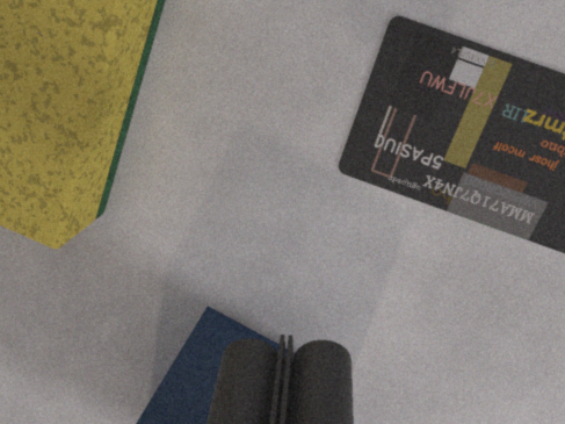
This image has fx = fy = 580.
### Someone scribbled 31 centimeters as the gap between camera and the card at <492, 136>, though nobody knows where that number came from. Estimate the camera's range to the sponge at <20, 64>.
The sponge at <20, 64> is at a depth of 16.9 centimeters.

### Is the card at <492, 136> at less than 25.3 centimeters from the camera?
yes

